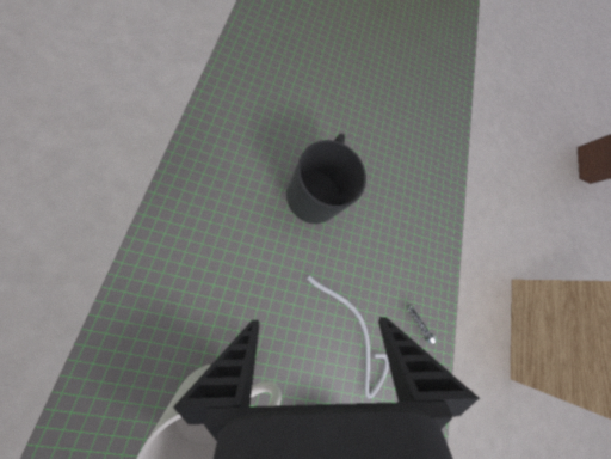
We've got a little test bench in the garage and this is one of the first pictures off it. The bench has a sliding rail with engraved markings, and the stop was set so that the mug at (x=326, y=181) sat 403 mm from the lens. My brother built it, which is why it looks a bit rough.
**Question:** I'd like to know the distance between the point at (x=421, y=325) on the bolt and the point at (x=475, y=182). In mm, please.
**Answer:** 1759 mm

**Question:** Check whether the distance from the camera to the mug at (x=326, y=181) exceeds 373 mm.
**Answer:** yes

